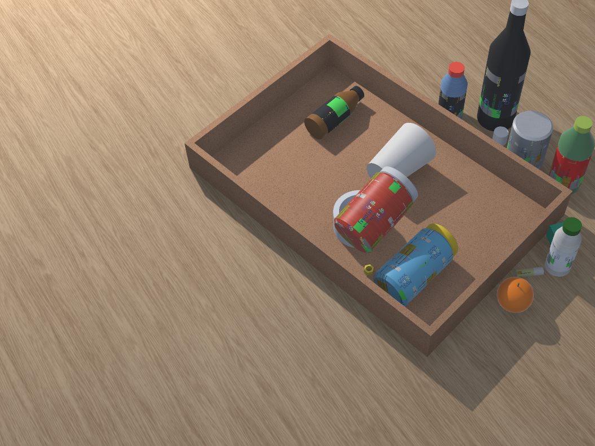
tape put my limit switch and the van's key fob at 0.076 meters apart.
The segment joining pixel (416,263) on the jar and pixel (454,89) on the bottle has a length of 0.39 meters.
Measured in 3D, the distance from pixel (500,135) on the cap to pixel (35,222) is 0.91 meters.
